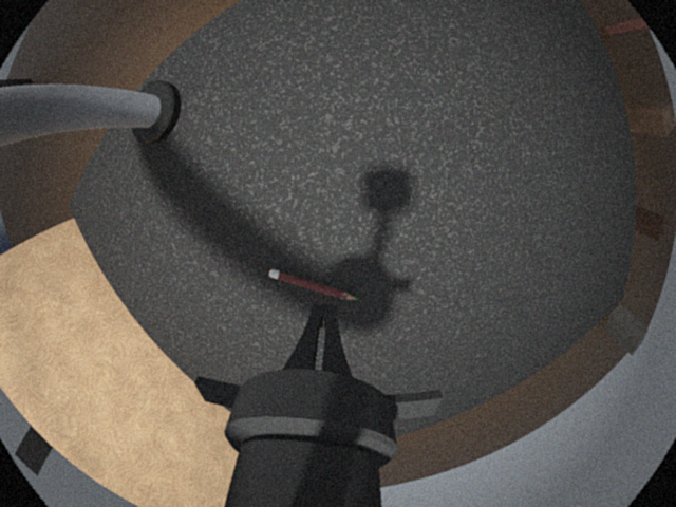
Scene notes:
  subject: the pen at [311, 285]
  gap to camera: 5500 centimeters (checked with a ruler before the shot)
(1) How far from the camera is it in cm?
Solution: It looks closer to 31.3 centimeters, so I'd double-check that 5500 centimeters.
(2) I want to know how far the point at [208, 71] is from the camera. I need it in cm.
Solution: That's 21.1 centimeters.
